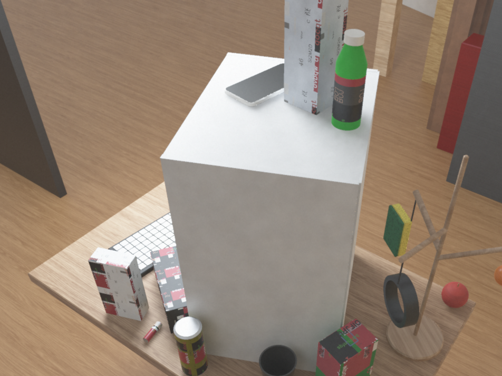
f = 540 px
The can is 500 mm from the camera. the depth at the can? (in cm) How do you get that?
Depth = 50.0 cm (as stated)
So the depth is 50.0 cm.
